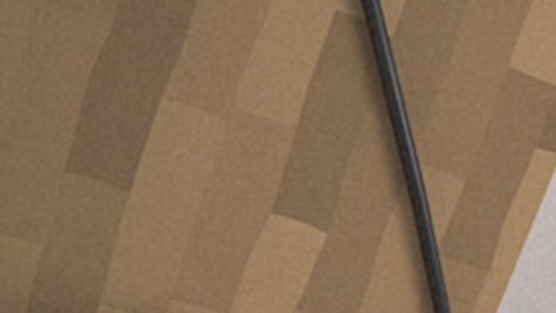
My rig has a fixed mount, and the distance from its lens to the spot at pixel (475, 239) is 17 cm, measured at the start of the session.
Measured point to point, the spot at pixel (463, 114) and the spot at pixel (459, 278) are 4.9 cm apart.
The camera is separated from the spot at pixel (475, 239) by 17 cm.
